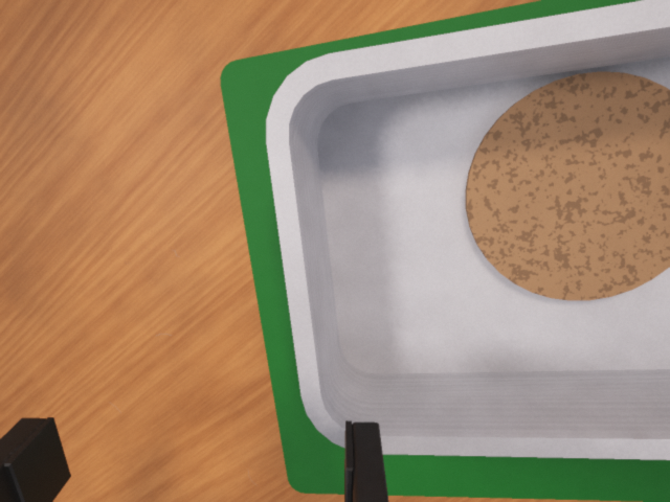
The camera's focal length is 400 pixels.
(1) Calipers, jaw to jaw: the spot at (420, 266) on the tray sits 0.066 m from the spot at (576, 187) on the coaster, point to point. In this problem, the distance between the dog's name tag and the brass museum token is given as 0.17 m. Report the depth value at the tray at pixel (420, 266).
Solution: 0.17 m.
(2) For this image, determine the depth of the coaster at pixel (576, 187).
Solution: 0.15 m.
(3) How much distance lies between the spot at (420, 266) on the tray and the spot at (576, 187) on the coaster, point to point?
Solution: 0.066 m.
